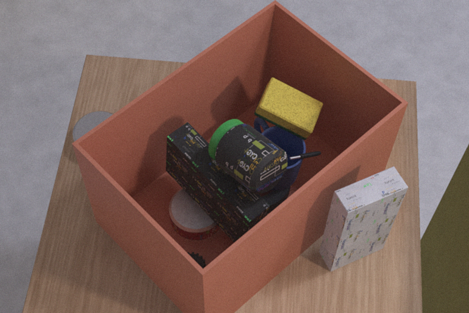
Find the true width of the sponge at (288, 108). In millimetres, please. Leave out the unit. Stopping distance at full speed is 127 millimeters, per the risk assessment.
63
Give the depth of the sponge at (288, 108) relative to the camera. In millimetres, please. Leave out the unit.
1122
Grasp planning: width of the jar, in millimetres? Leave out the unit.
69
